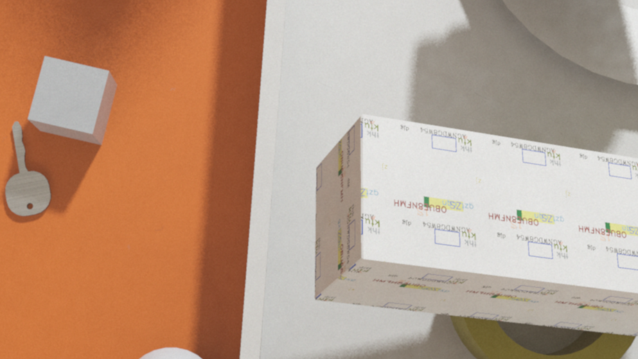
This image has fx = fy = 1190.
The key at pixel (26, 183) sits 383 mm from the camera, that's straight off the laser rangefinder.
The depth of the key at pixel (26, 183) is 383 mm.
